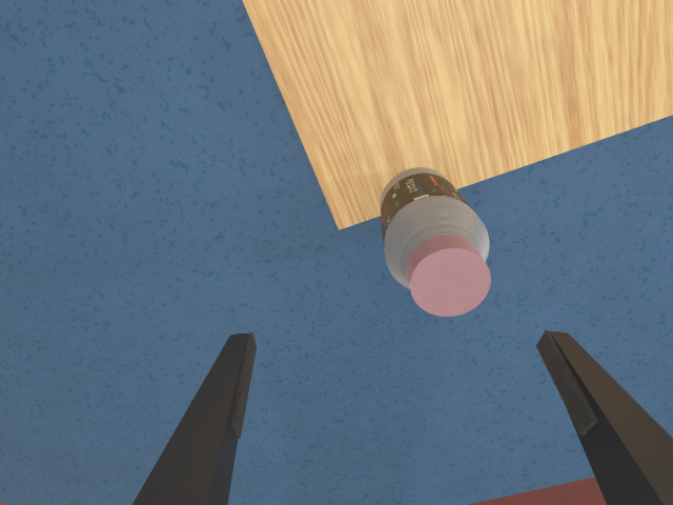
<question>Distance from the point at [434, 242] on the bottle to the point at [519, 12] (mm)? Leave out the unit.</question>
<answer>132</answer>
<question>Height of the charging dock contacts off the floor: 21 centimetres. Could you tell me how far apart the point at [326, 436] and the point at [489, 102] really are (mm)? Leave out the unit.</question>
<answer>284</answer>
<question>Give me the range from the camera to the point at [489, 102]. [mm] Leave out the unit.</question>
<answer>201</answer>
